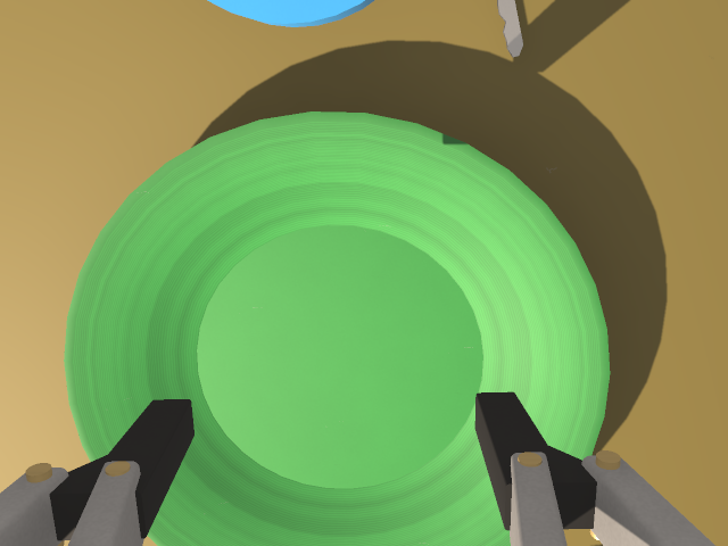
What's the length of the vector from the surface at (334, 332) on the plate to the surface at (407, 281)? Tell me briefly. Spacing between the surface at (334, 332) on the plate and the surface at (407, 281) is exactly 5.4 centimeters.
No need to estimate: it's 5.4 centimeters.

